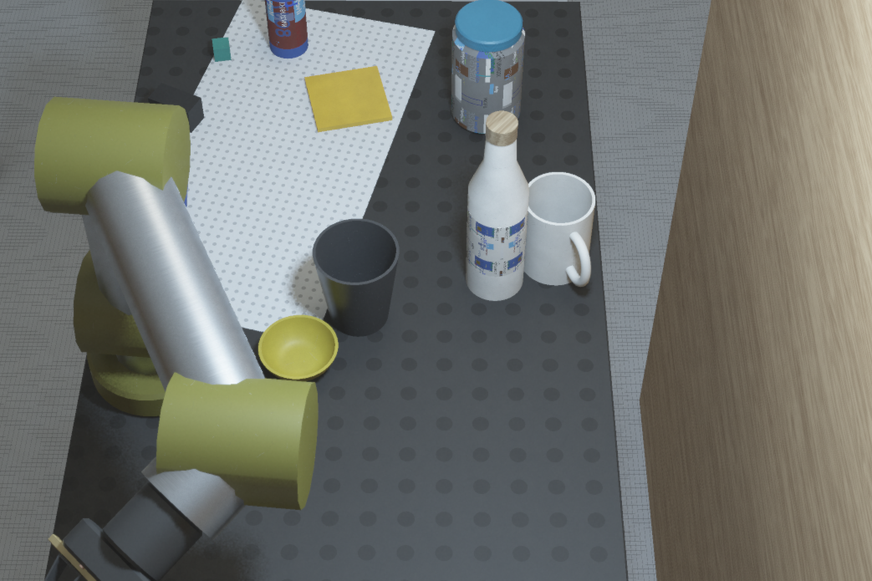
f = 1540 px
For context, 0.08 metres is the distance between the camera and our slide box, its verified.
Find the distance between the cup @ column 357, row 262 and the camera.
Its depth is about 1.57 metres.
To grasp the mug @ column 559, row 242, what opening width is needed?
0.07 metres, roughly.
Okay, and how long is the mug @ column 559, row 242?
I'd put the mug @ column 559, row 242 at 0.12 metres.
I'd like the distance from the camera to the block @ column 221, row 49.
That's 1.81 metres.
